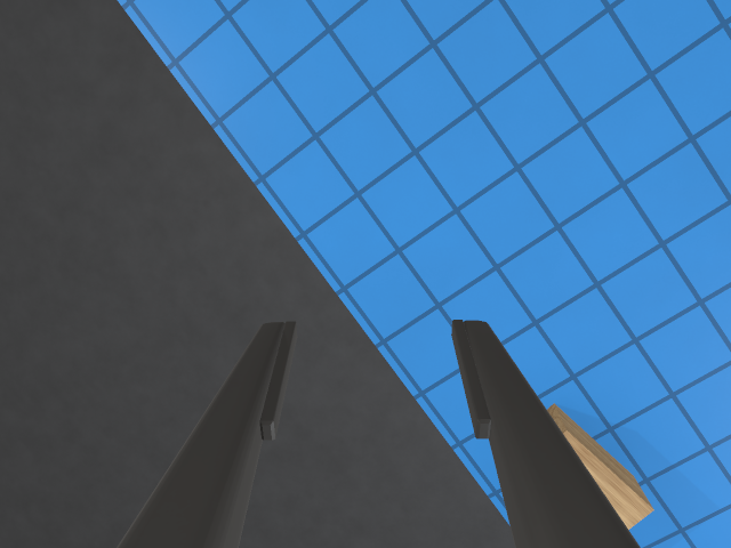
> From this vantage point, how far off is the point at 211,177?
It's 48.7in away.
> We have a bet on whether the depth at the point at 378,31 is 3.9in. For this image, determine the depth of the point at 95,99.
I'd estimate 48.4in.
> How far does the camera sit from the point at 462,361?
Close to 4.3in.
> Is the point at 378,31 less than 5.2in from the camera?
nope
